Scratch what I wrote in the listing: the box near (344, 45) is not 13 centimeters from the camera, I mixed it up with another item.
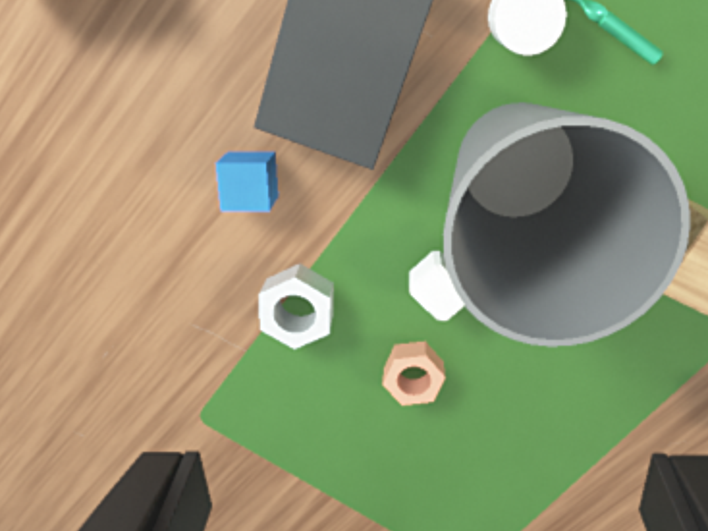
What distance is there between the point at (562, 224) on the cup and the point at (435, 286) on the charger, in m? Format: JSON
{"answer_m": 0.073}
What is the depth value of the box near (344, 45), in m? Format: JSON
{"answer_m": 0.293}
